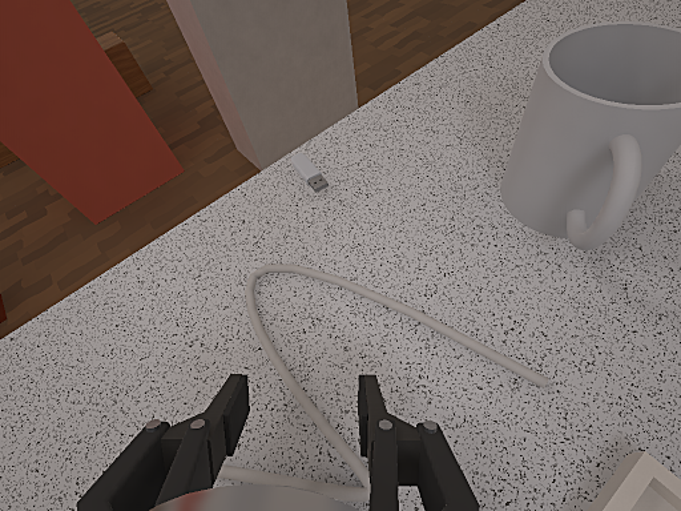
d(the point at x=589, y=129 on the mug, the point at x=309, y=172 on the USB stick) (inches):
7.4
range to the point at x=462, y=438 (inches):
6.9
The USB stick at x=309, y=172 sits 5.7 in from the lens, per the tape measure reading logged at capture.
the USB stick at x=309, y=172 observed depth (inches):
5.7
